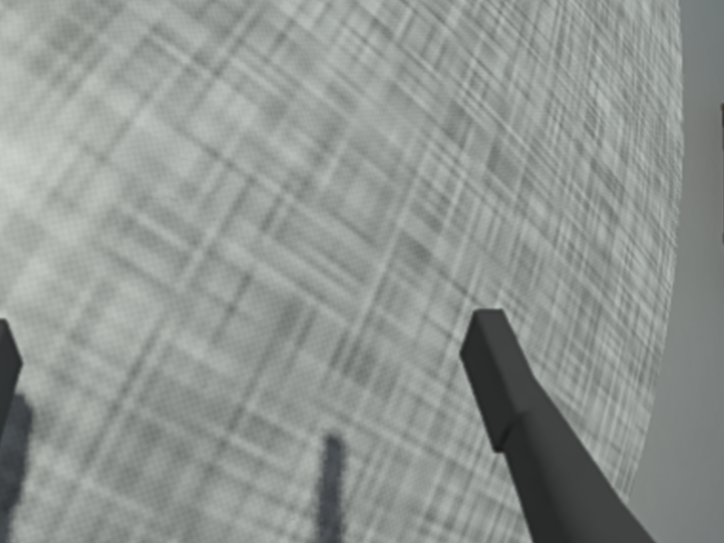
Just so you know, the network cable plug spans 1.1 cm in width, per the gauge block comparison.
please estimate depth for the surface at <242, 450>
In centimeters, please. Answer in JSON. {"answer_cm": 15.6}
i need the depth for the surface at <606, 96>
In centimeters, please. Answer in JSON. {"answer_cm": 31.5}
